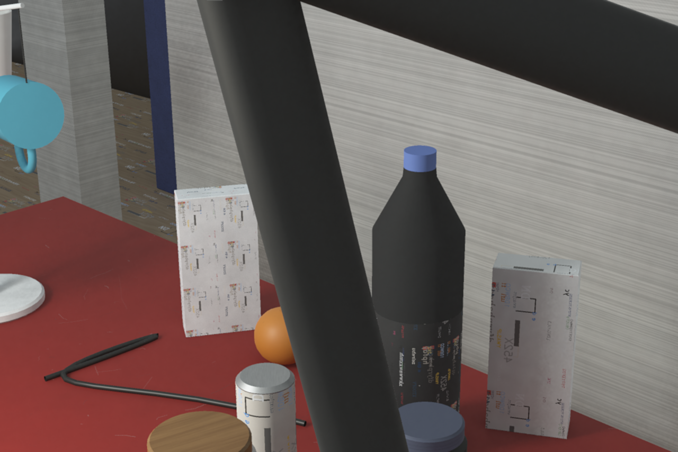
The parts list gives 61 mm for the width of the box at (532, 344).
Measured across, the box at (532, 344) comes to 61 mm.
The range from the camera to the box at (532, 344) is 829 mm.
